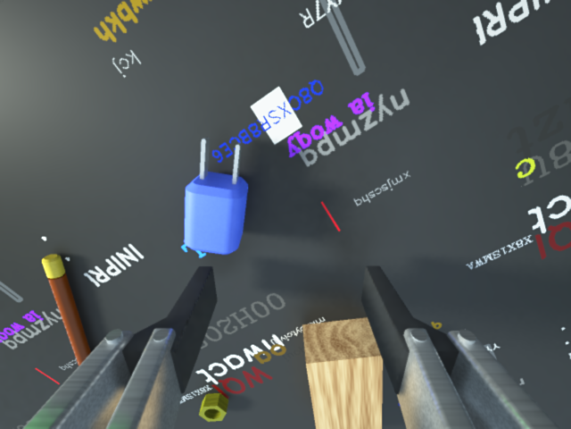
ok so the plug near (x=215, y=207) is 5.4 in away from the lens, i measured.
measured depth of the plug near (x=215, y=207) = 5.4 in
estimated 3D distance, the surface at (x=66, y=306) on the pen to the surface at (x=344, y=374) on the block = 8.1 in
